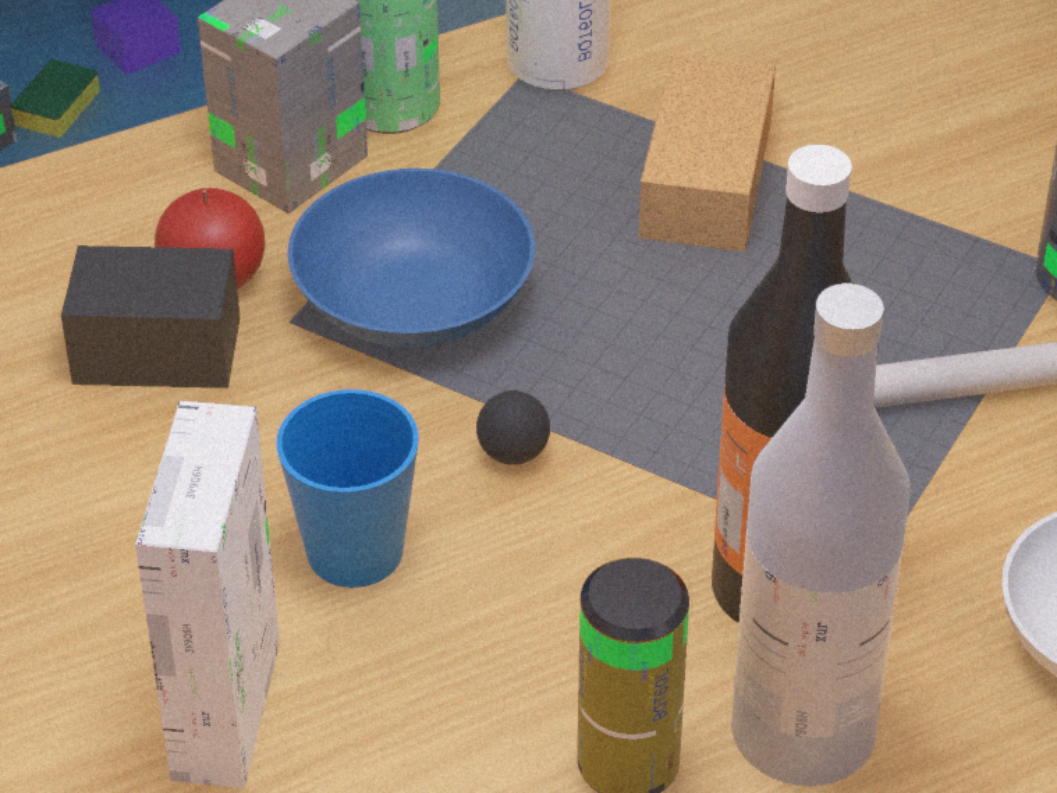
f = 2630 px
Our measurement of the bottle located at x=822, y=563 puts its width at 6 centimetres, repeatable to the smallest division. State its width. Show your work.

Actual span = 6.0 cm (given)
Answer: 6.0 cm
